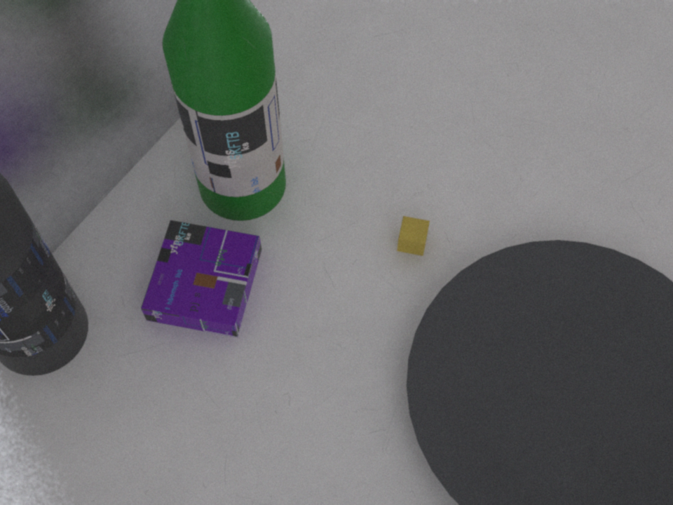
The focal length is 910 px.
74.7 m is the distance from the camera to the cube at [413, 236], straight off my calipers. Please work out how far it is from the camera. Roughly 74.7 cm. The 74.7 m figure must have the wrong number or unit.
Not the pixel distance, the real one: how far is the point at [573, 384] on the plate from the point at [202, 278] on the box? About 30.4 cm.
